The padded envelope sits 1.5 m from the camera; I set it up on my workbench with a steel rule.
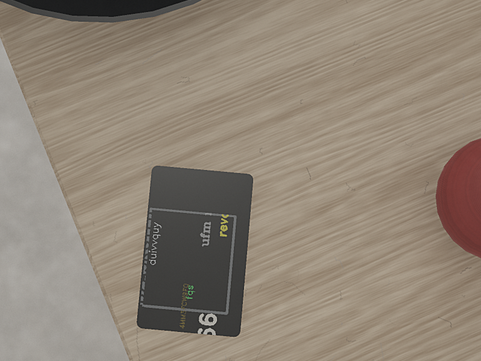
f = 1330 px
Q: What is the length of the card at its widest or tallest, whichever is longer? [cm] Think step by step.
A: Depth ≈ 69.8 cm
Edges: (188, 332), (202, 170)
Span in pixels = sqrt((202 - 188)^2 + (332 - 170)^2) = 163 px
True span = depth * span in pixels / focal length = 69.8 * 163 / 1330 = 8.6 cm
